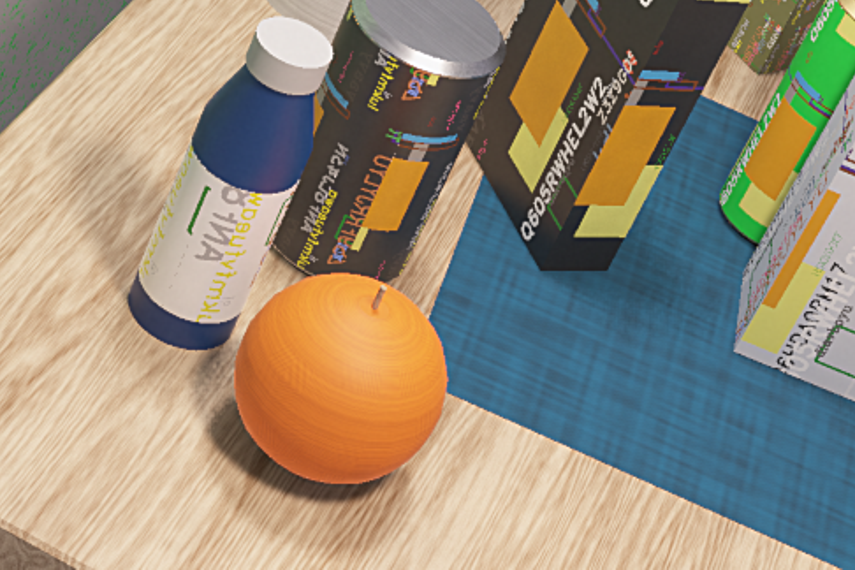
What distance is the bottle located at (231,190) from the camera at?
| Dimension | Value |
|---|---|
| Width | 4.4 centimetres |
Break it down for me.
True span = 4.4 cm (given)
Edge pixels: (181, 160), (288, 206)
Apparent span = sqrt((288 - 181)**2 + (206 - 160)**2) = 116 px
Focal length ~ 2810 px
Depth = focal length * true span / apparent span = 2810 * 4.4 / 116 = 106.6 cm
